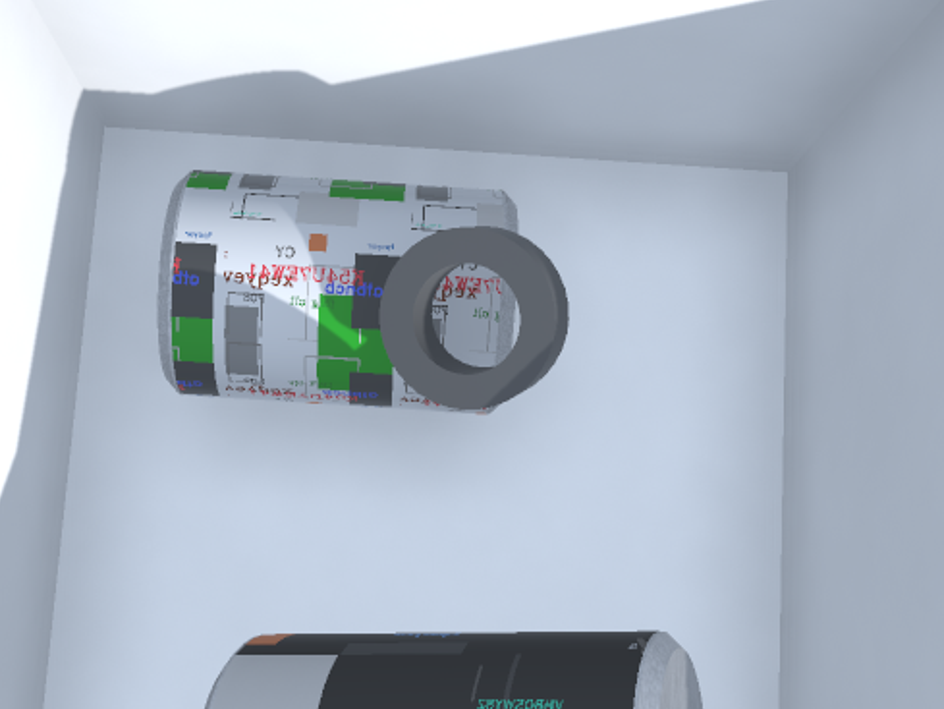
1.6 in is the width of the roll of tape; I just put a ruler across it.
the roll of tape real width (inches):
1.6
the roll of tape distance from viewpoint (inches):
11.9
